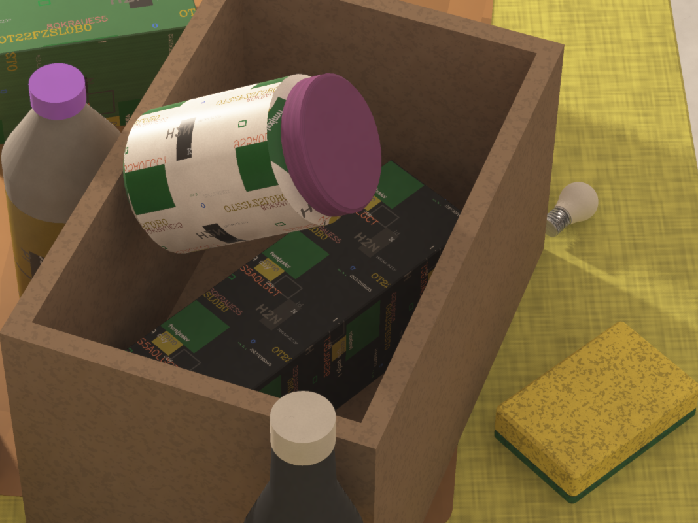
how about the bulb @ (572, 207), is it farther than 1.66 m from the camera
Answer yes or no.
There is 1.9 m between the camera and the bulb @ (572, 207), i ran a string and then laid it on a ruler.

Yes.

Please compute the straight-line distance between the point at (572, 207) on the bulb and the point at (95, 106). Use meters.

0.37

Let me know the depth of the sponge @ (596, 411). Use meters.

1.76

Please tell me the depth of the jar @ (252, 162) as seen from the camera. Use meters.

1.6

